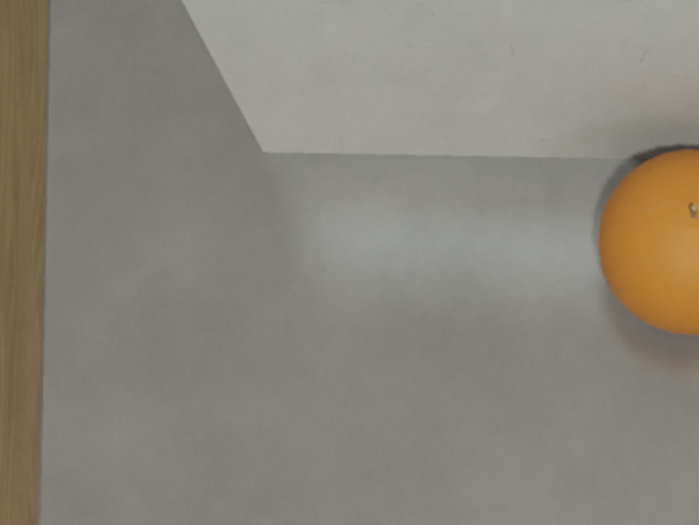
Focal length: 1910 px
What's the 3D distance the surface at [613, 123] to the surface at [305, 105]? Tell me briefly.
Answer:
Around 13.4 centimeters, point to point.
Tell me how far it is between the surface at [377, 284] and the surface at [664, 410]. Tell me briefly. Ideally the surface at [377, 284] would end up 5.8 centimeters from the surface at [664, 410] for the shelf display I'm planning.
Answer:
Just about 14 centimeters.
